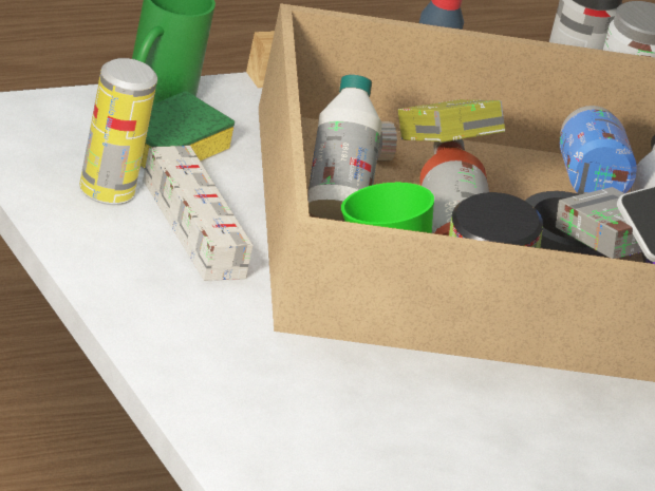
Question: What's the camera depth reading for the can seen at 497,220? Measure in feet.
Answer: Approx. 14.1ft

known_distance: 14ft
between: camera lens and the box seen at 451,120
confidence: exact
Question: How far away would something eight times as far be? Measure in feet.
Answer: 112ft

